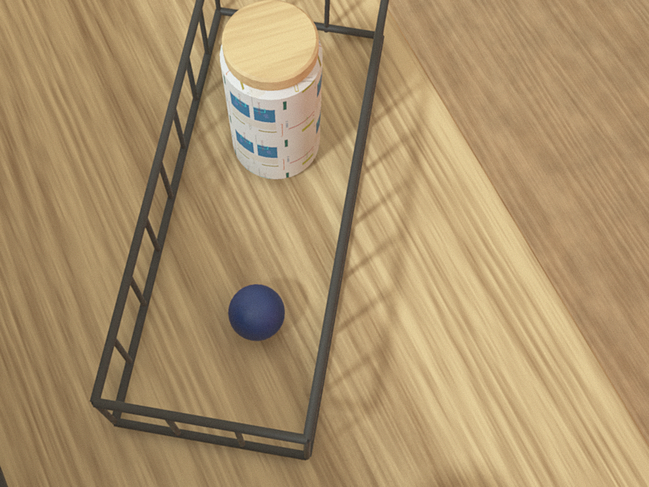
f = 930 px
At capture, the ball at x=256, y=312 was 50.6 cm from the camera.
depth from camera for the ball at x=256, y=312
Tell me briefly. 50.6 cm.
